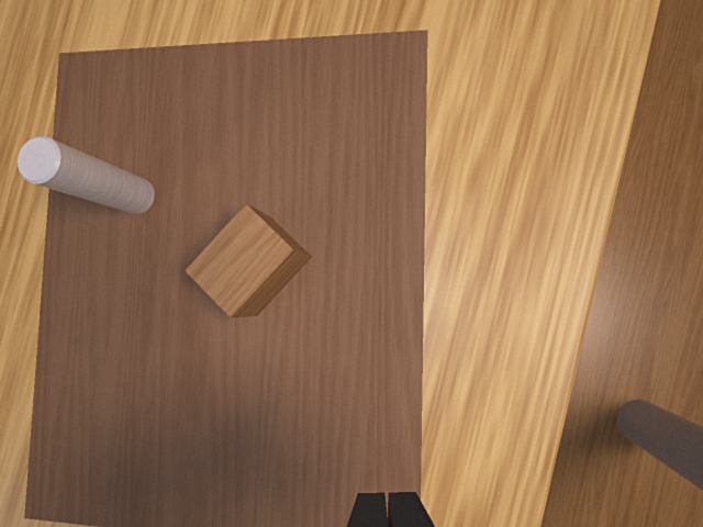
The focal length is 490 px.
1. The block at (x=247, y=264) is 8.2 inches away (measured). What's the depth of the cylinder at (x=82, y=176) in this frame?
8 inches
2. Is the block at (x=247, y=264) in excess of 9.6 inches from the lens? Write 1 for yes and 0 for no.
0
